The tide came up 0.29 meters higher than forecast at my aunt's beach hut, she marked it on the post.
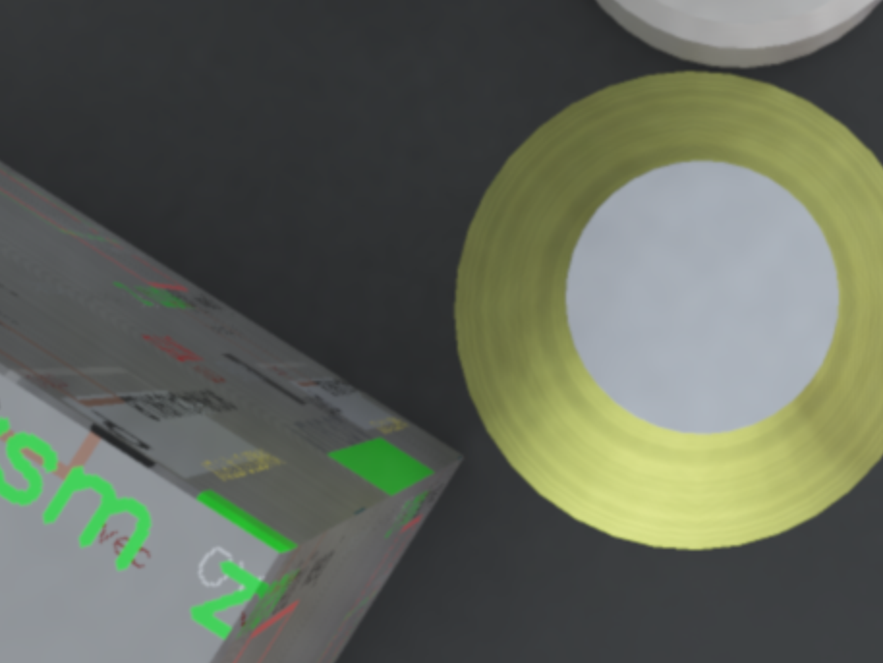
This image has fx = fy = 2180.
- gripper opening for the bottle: 0.06 meters.
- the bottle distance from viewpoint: 0.24 meters.
